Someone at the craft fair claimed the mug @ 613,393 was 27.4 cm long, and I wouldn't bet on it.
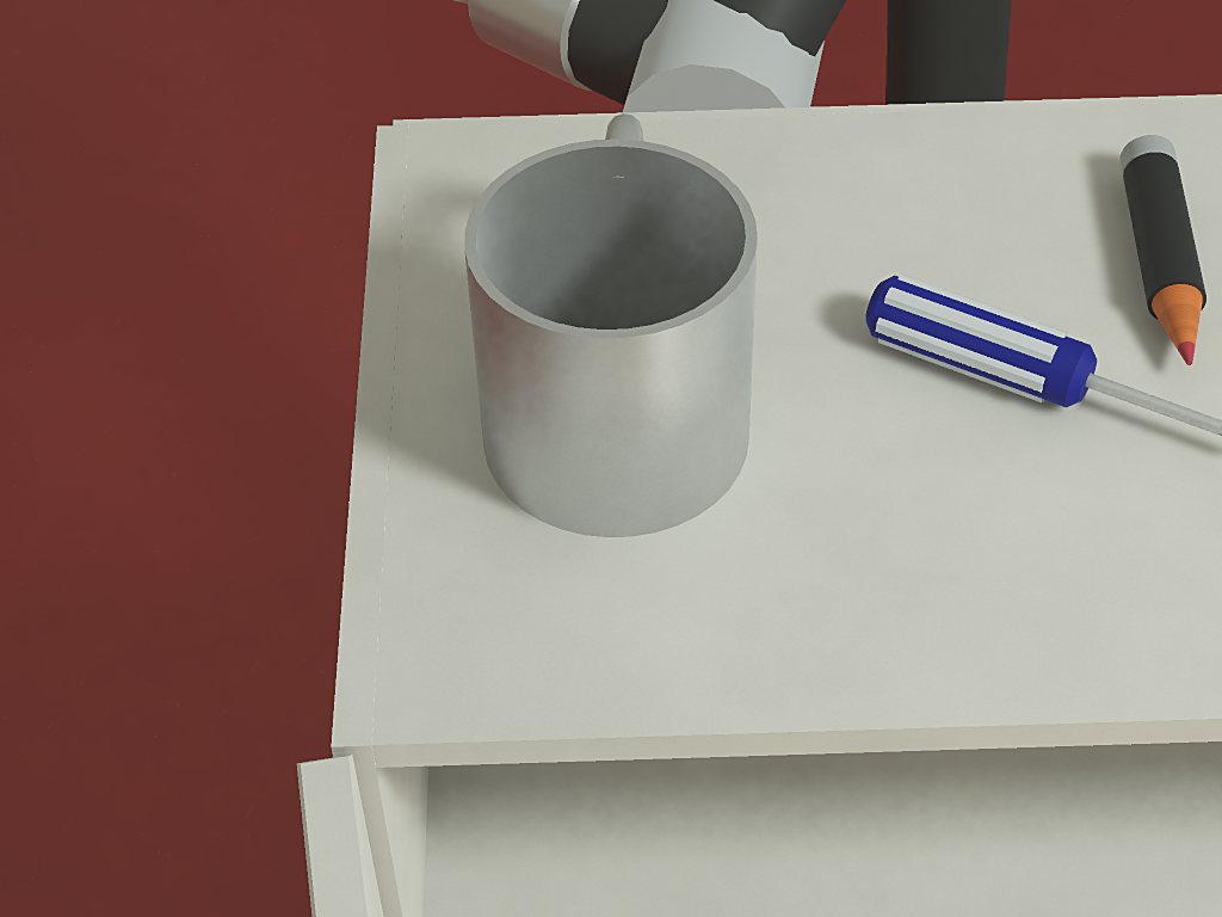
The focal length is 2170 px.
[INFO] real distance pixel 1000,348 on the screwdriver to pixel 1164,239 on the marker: 7 cm
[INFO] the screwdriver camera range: 61 cm
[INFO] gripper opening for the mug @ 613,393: 7.3 cm
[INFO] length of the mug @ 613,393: 10.7 cm
